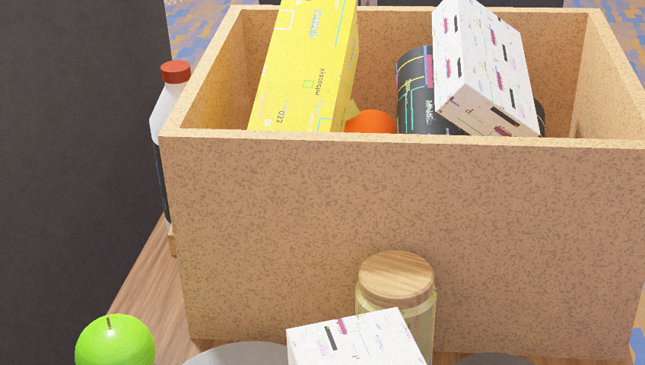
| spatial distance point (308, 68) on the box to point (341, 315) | 225 mm |
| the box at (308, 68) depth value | 709 mm |
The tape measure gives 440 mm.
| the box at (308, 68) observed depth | 440 mm |
